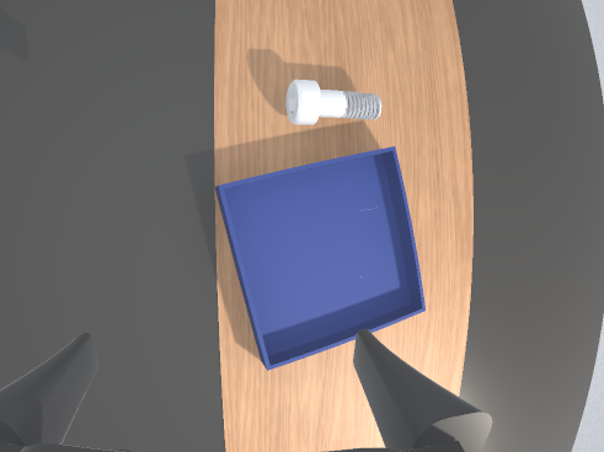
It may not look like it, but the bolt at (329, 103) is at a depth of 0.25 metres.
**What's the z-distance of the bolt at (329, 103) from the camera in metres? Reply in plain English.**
The bolt at (329, 103) has a depth from the camera of 0.25 metres.

